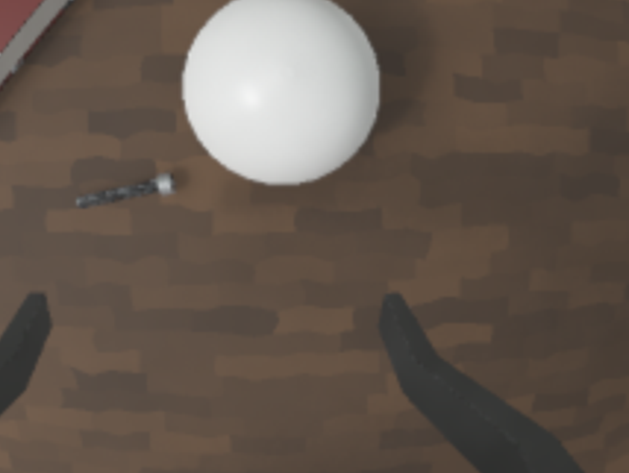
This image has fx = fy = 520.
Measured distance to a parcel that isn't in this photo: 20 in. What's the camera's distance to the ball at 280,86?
4.7 in
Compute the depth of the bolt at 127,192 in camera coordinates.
6.6 in
